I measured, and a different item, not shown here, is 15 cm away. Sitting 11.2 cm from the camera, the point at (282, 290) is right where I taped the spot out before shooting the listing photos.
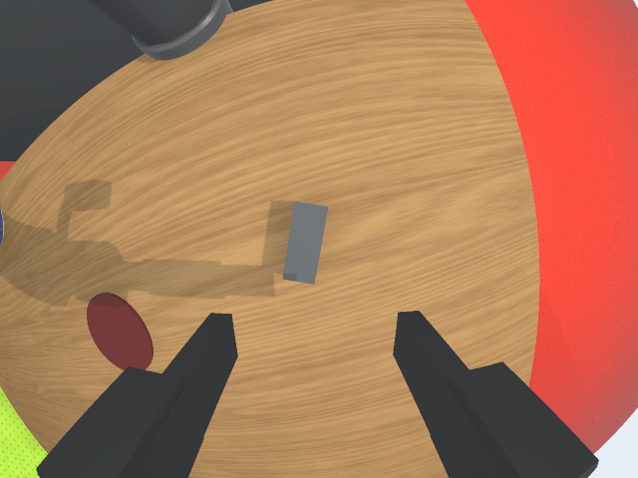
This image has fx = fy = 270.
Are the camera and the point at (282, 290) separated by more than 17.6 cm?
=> no
